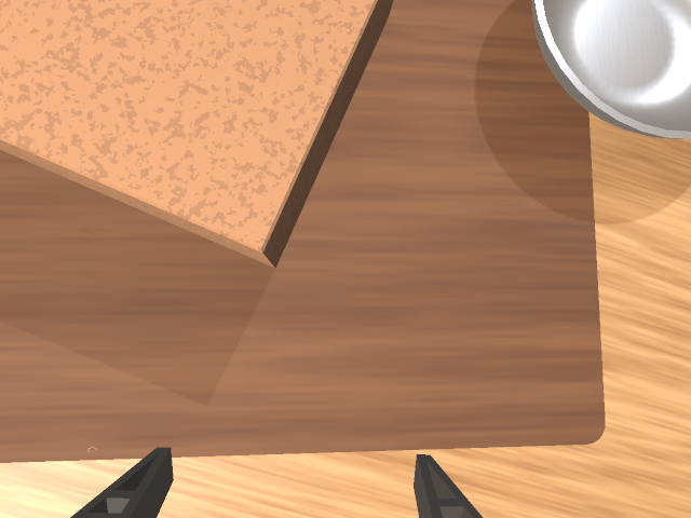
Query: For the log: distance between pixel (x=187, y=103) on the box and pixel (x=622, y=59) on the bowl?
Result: 185 millimeters.
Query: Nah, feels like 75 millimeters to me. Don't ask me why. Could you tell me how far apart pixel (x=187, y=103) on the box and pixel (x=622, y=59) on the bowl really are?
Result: 185 millimeters.
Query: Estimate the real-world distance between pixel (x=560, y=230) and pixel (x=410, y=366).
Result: 86 millimeters.
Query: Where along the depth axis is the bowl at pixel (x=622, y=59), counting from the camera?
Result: 192 millimeters.
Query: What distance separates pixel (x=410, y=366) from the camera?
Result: 175 millimeters.
